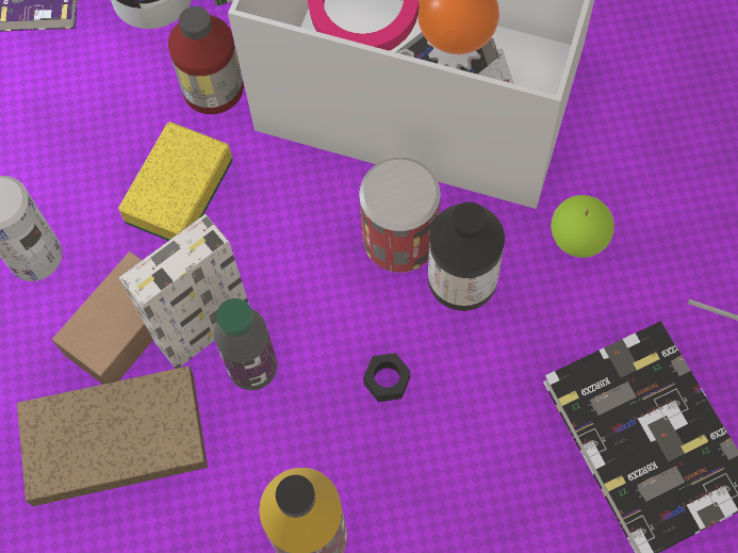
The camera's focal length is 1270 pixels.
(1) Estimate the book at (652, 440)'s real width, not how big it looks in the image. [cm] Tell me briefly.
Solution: 12.8 centimetres or so.
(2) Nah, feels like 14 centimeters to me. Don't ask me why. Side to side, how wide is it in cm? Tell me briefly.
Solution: About 12.8 centimetres across.
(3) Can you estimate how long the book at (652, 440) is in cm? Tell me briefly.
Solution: Around 18.1 centimetres long.
